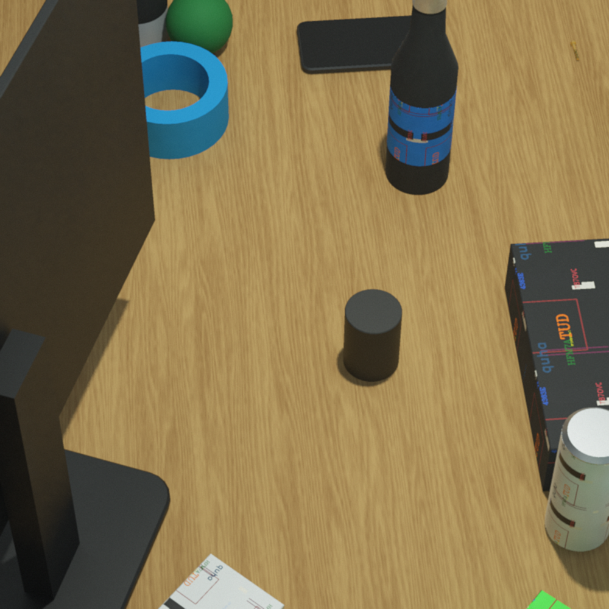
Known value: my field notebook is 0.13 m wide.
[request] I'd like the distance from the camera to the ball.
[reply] Depth: 1.83 m.
